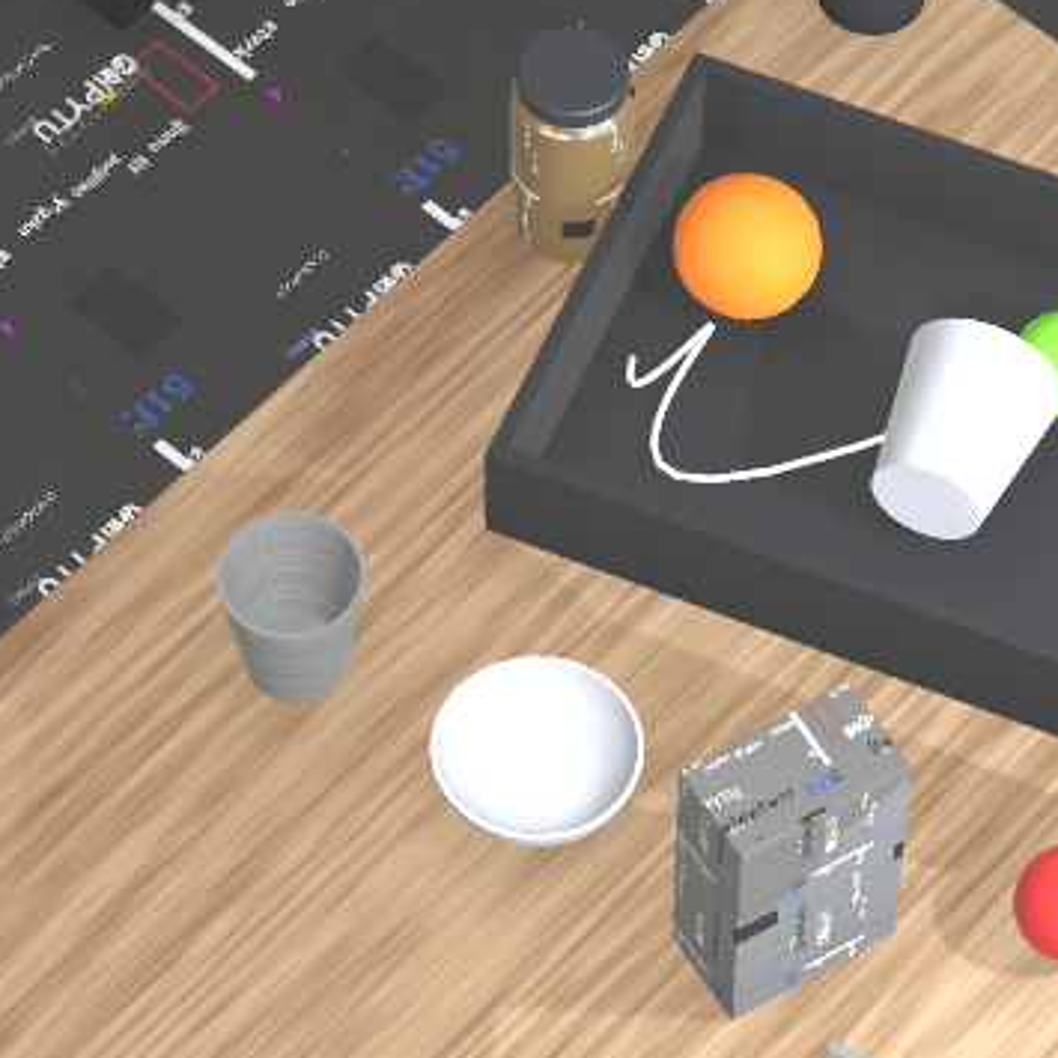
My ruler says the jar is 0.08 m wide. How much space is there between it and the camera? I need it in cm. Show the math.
True size ≈ 8.0 cm (your figure)
Edge pixels: (514, 144), (630, 144)
Size in the image = 630 − 514 = 116 px
Focal length ≈ 6210 px
Distance = focal length × true size ÷ size in the image = 6210 × 8.0 ÷ 116 = 428.3 cm
